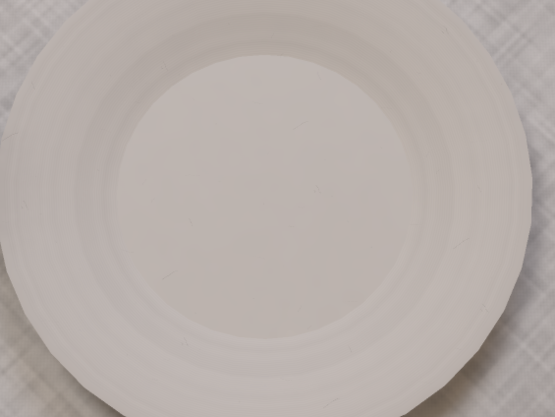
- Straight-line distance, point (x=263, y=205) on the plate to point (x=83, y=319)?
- Roughly 0.08 m.
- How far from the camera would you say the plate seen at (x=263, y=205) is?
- Roughly 0.465 m.
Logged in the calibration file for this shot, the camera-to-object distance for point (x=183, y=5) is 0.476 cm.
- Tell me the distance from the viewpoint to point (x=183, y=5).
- That 0.476 cm doesn't fit this picture. I'd estimate 0.476 m.
